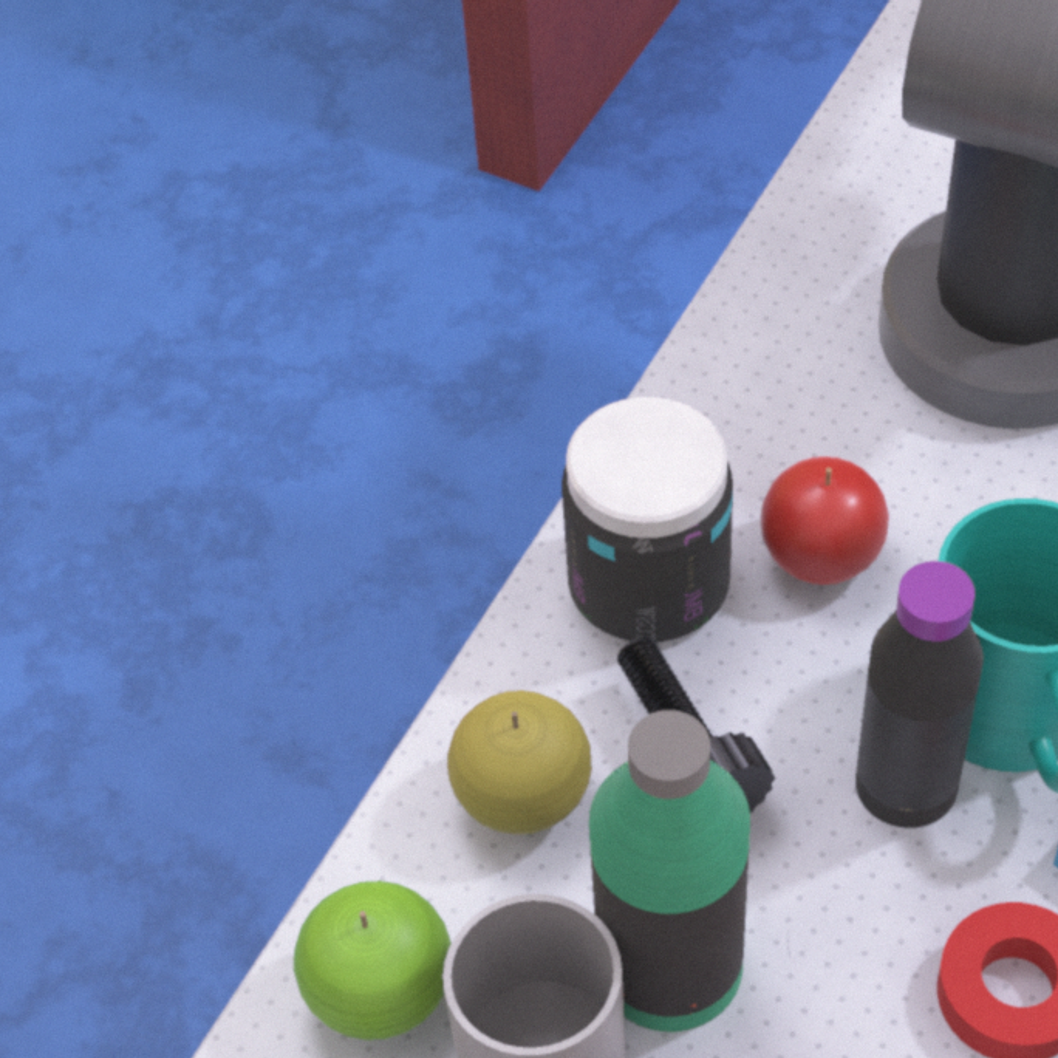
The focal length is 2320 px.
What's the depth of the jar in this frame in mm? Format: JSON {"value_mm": 1008}
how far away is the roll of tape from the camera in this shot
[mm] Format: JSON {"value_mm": 955}
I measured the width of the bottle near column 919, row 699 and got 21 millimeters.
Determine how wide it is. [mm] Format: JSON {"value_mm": 21}
